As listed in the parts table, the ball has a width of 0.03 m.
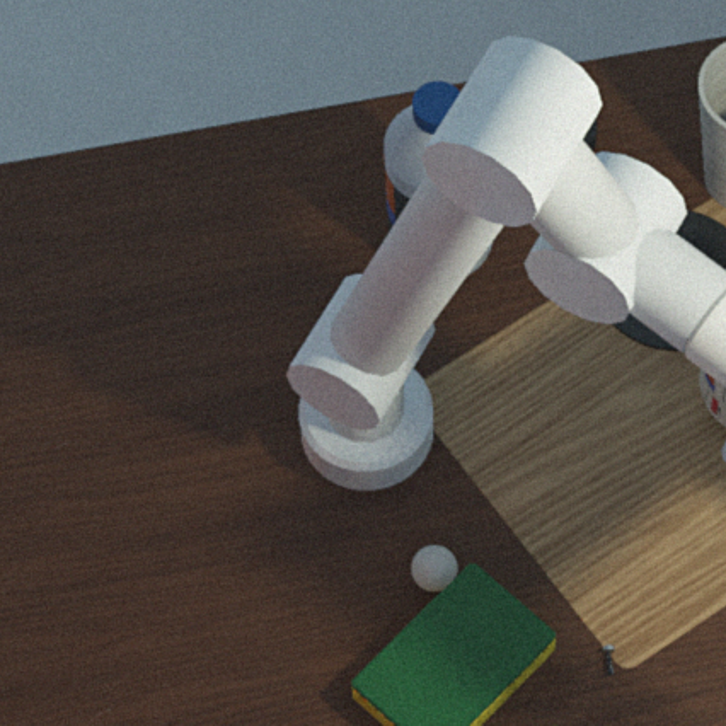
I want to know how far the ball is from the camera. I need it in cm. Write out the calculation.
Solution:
Real span = 3.0 cm (from the question)
Endpoints: (418, 583), (449, 552)
Span in the image = √((449 − 418)² + (583 − 552)²) = 44 px
Focal length ≈ 2880 px
Distance from the camera = focal length × real span ÷ span in the image = 2880 × 3.0 ÷ 44 = 196.4 cm
